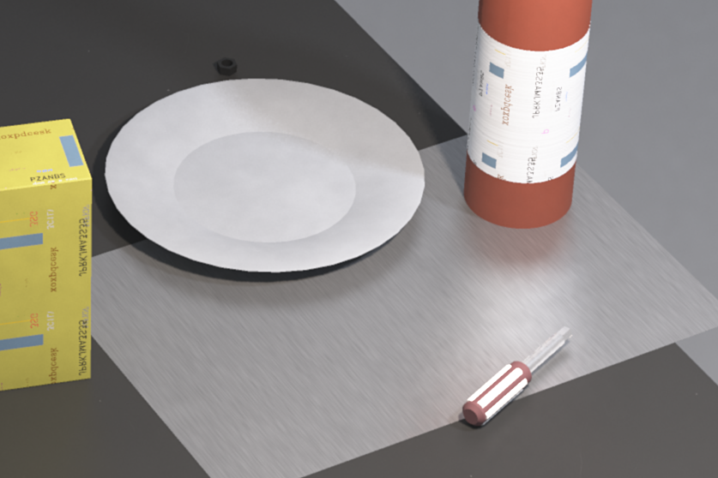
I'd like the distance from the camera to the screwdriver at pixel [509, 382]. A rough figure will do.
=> Close to 2.6 m.
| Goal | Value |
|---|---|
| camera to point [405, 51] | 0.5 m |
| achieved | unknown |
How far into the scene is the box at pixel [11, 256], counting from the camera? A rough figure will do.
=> Close to 2.5 m.
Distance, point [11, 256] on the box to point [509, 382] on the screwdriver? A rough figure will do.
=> 0.3 m or so.
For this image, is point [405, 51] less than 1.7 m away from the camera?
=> no
